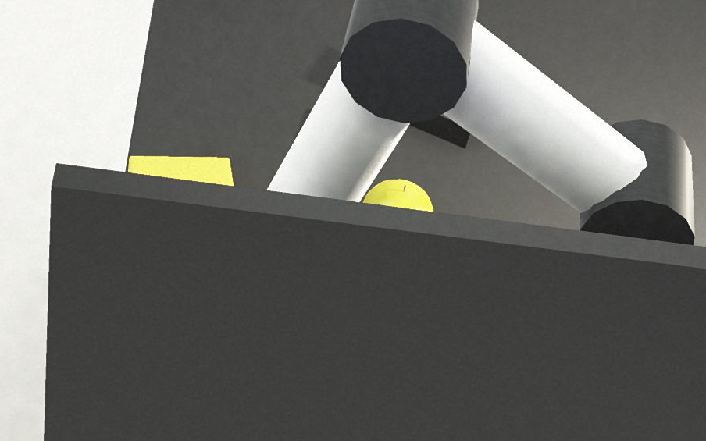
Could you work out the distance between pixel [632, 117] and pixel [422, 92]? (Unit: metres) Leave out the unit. 0.928
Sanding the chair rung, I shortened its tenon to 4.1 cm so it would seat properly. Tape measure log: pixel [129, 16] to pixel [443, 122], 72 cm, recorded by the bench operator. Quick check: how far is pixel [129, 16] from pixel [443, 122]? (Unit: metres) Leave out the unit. 0.72
